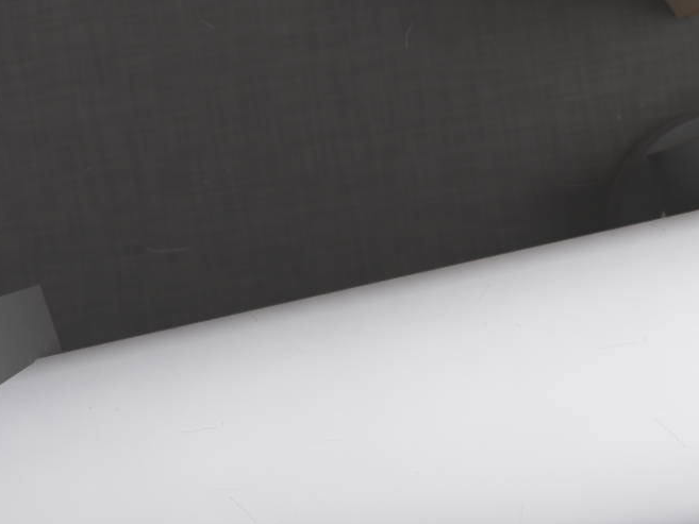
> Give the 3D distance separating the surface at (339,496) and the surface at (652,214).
0.668m
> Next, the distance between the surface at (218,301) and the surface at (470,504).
0.702m
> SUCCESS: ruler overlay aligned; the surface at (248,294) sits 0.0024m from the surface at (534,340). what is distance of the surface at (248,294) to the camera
1.19m
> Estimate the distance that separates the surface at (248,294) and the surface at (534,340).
It looks closer to 0.709m, so I'd double-check that 0.0024m.
